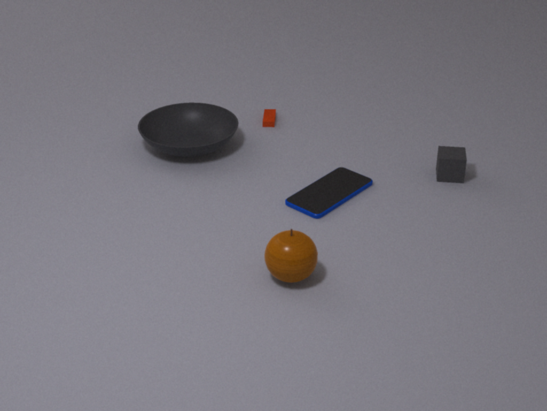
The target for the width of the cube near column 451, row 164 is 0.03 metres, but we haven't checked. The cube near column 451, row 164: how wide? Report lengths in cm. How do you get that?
Distance ≈ 139.9 cm
Opposite edges: (436, 163), (466, 165)
Size in pixels = sqrt((466 - 436)^2 + (165 - 163)^2) = 30 px
Focal length ≈ 890 px
True size = distance * size in pixels / focal length = 139.9 * 30 / 890 = 4.7 cm
